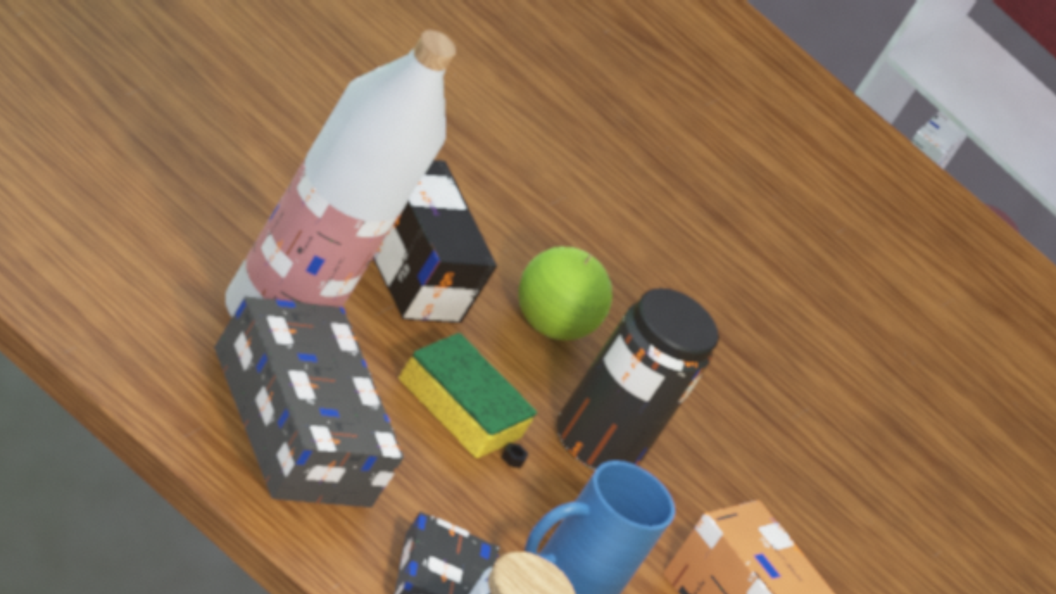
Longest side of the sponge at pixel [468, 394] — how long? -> 0.11 meters
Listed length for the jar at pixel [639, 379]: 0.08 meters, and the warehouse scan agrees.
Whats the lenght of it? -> 0.08 meters
